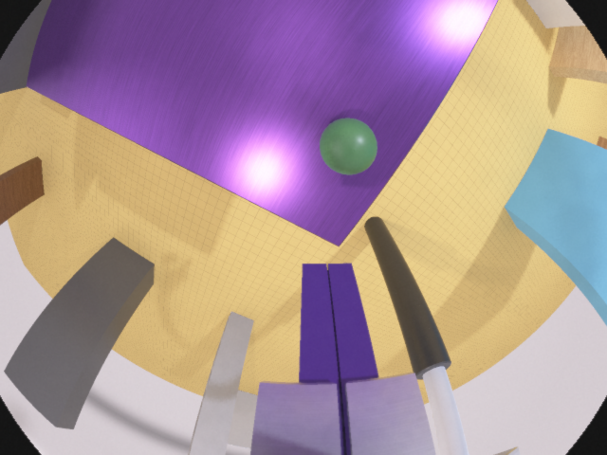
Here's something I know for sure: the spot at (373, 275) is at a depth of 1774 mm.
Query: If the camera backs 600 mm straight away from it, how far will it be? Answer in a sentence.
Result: Going by the figure you gave, it's 2374 mm.
